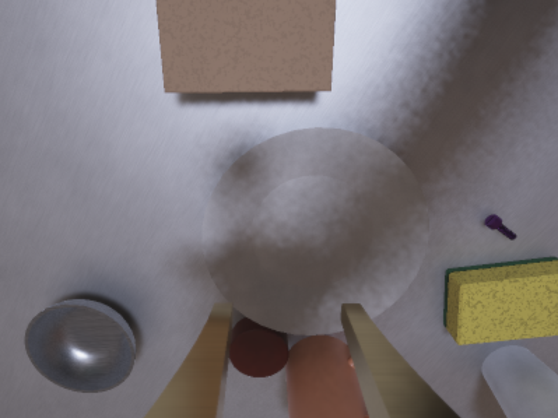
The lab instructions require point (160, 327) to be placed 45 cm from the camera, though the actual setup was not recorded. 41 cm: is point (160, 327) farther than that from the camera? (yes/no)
No
